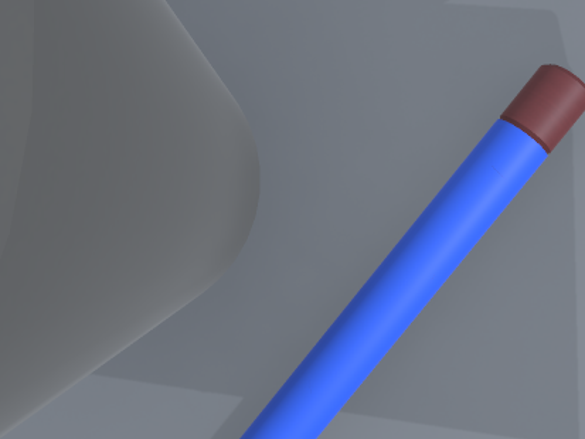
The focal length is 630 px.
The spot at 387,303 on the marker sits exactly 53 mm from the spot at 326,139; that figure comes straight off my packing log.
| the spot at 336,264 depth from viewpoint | 186 mm |
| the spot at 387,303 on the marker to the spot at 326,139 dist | 53 mm |
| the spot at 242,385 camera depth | 192 mm |
